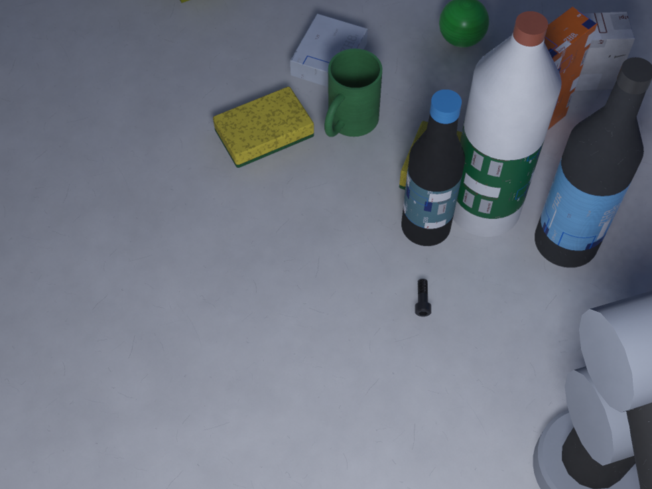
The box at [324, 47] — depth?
approx. 1228 millimeters
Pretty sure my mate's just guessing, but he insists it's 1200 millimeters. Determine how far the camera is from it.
approx. 1228 millimeters
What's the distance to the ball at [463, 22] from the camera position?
approx. 1213 millimeters
